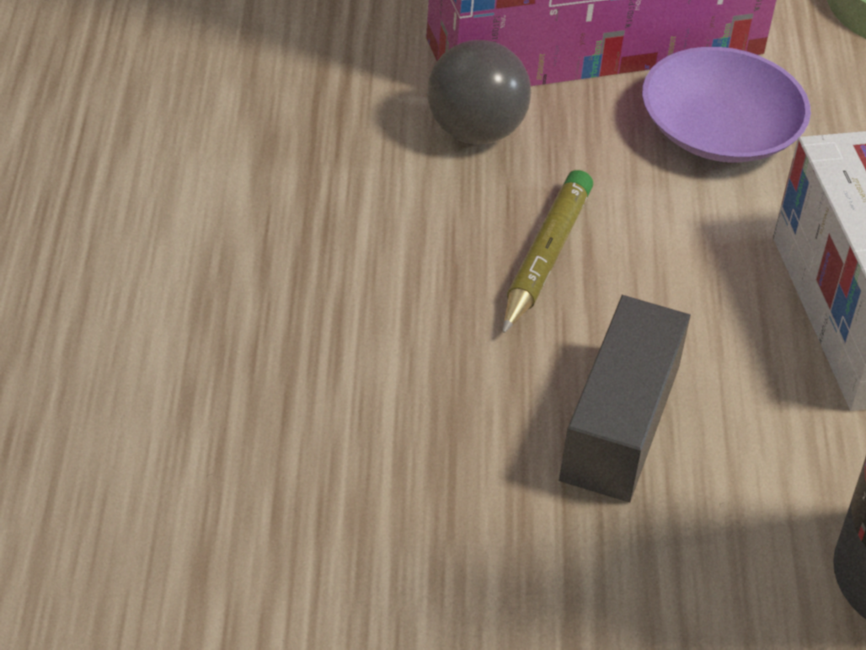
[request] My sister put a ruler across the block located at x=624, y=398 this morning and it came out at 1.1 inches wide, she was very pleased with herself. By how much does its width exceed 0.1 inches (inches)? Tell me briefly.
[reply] That would be 1 inch.
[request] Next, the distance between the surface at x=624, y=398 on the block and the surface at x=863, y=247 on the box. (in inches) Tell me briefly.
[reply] Straight line: 4.2 inches.
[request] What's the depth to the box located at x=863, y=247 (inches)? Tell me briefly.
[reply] That's 28 inches.
